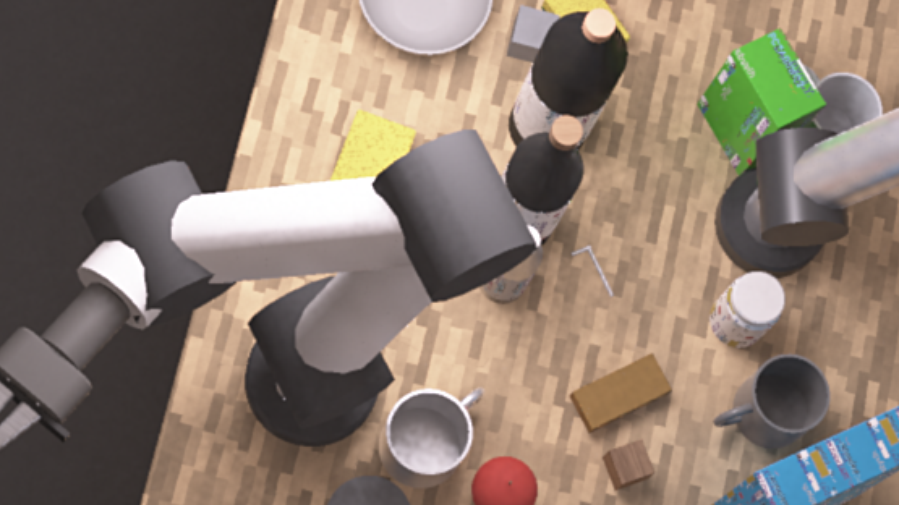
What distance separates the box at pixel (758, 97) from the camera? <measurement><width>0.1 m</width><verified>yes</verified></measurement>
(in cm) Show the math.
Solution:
Actual span ≈ 10.0 cm (given)
Edge pixels: (730, 54), (776, 130)
Span in the image = sqrt((776 - 730)^2 + (130 - 54)^2) = 89 px
Focal length ≈ 2310 px
Distance from the camera = focal length * actual span / span in the image = 2310 * 10.0 / 89 = 259.6 cm
